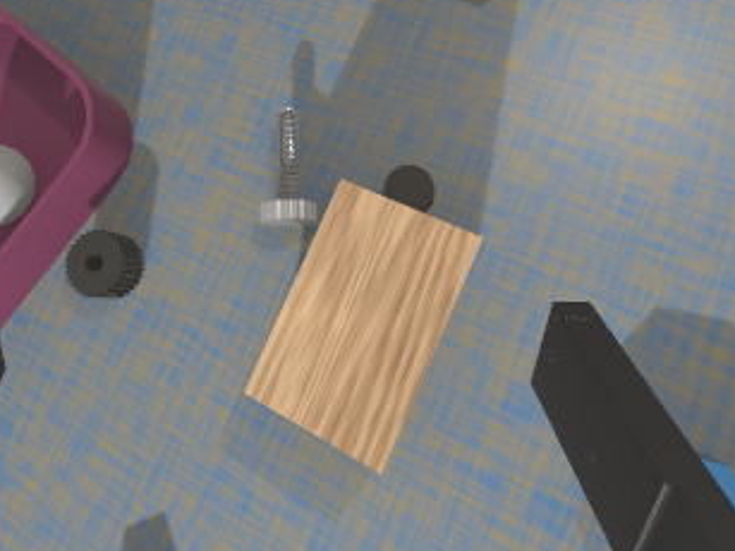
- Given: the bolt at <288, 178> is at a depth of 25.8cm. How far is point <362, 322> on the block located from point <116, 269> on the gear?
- 11.5cm
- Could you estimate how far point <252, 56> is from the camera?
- 28cm
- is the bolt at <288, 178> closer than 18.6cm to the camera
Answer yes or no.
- no
